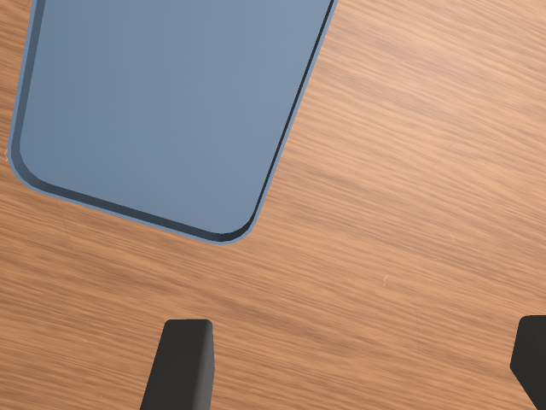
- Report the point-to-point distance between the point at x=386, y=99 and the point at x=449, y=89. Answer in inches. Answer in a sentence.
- That's roughly 1.8 inches.
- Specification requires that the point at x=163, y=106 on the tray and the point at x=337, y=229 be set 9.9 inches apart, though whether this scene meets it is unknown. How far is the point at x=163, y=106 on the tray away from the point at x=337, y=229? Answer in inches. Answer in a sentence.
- It comes to 6.2 inches.
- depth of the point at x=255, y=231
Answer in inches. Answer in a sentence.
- That's 15.6 inches.
